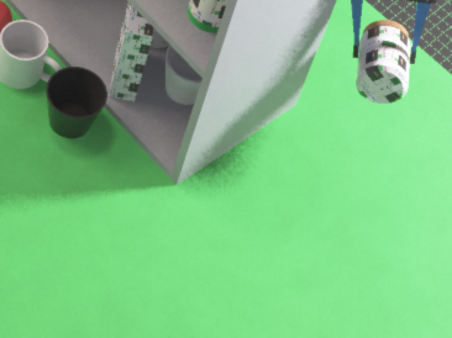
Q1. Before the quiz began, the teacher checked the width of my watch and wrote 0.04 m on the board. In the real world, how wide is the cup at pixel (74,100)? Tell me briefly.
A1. Something like 0.09 m.

